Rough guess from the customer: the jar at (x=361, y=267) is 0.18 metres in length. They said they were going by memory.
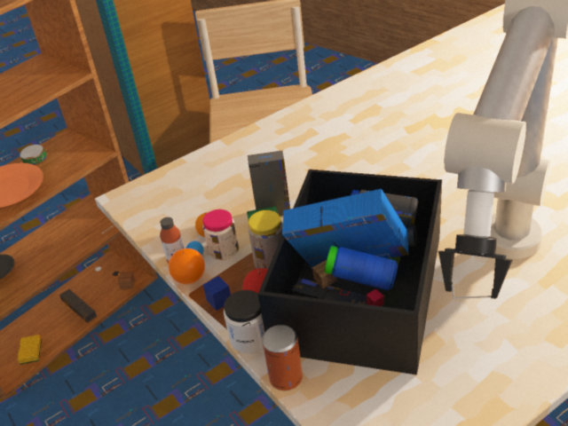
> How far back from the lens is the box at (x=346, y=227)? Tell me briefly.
Looks like 1.42 metres.
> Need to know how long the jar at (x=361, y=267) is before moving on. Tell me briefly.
0.13 metres or so.
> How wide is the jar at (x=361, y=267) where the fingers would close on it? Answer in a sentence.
I'd estimate 0.06 metres.
